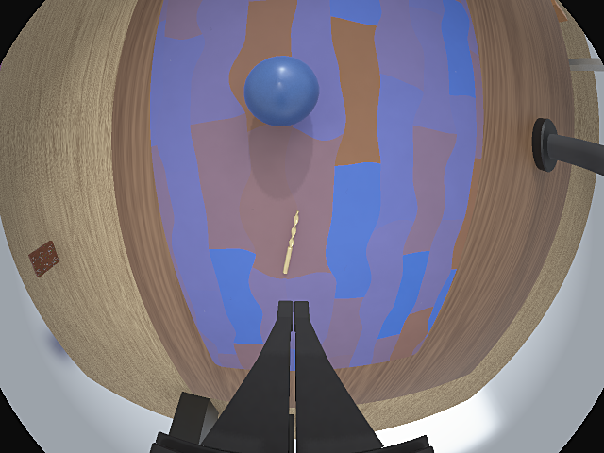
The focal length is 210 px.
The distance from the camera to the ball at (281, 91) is 11.5 centimetres.
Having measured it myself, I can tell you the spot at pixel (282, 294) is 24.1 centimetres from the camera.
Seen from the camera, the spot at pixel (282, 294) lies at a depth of 24.1 centimetres.
